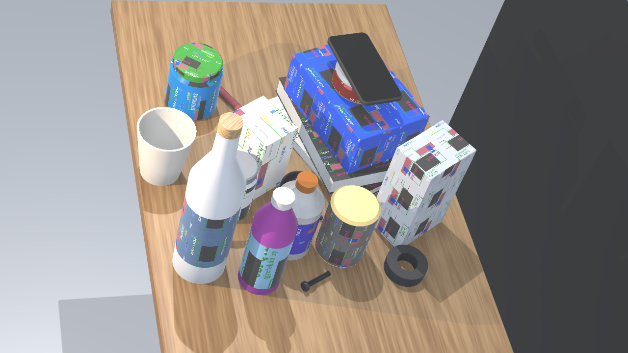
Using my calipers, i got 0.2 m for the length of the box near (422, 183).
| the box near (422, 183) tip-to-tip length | 0.2 m. |
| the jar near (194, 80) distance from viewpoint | 1.68 m. |
